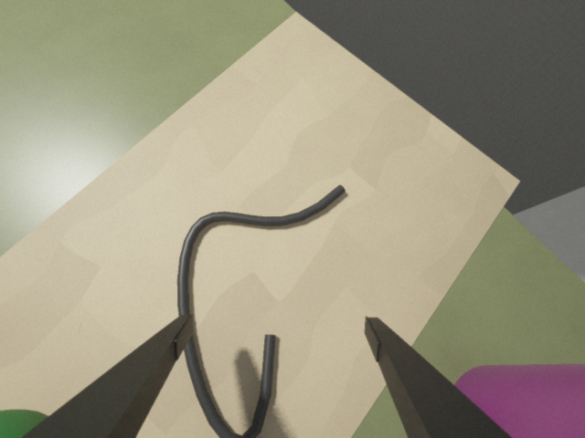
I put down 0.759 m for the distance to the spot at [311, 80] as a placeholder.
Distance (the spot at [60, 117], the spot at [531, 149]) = 0.659 m
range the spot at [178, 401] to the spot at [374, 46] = 0.71 m
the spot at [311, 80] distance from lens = 0.23 m
